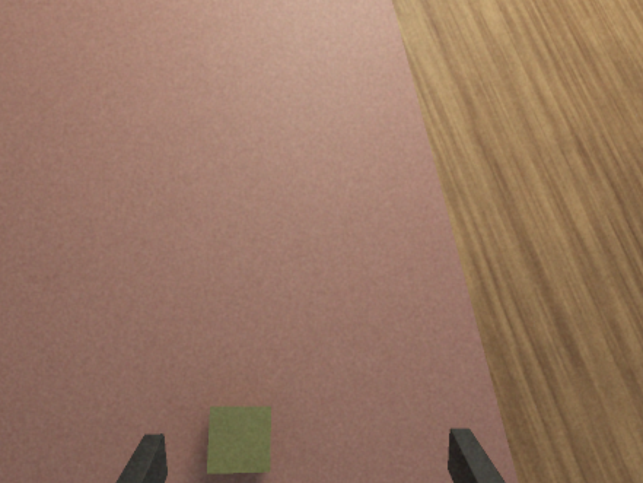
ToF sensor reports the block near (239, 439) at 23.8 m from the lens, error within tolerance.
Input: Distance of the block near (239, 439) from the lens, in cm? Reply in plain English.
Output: I think there's been a mix-up: it looks like 23.8cm, not 23.8 m.
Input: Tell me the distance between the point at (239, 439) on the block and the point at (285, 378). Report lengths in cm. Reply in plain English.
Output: Roughly 5cm in a straight line.
